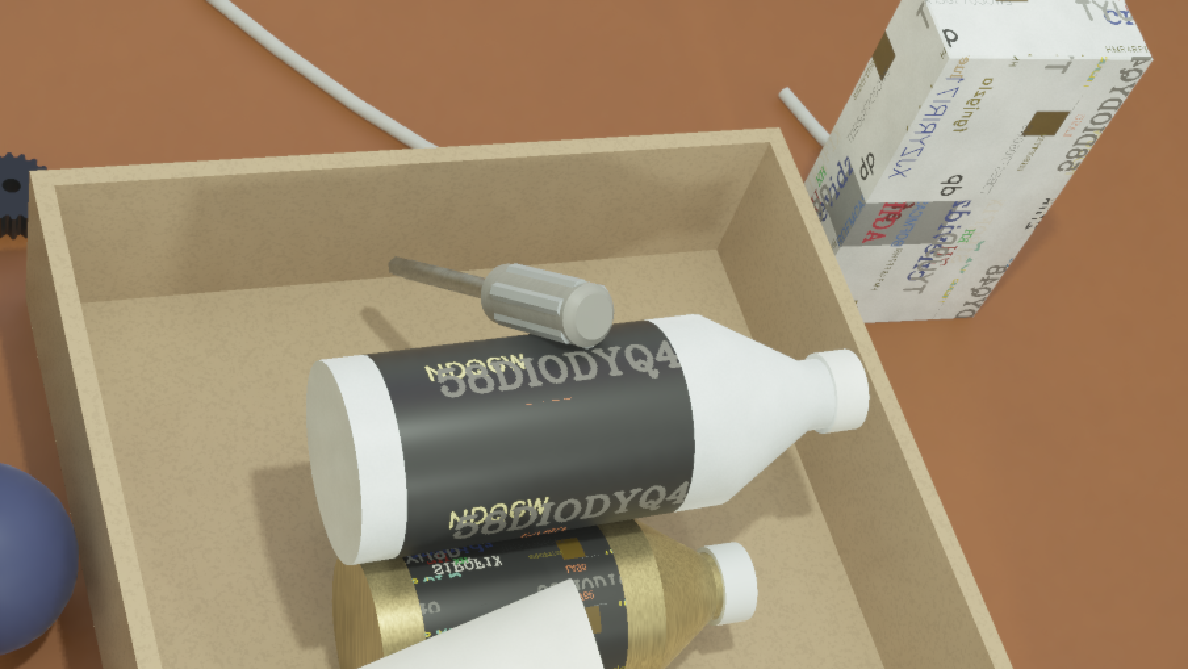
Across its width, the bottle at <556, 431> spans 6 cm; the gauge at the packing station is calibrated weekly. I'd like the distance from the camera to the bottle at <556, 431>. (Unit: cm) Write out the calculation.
Actual size ≈ 6.0 cm, as given
Edges: (576, 346), (604, 522)
Size in the image = √((604 - 576)² + (522 - 346)²) = 178 px
Focal length ≈ 1970 px
Distance from the camera = focal length × actual size / size in the image = 1970 × 6.0 / 178 = 66.4 cm
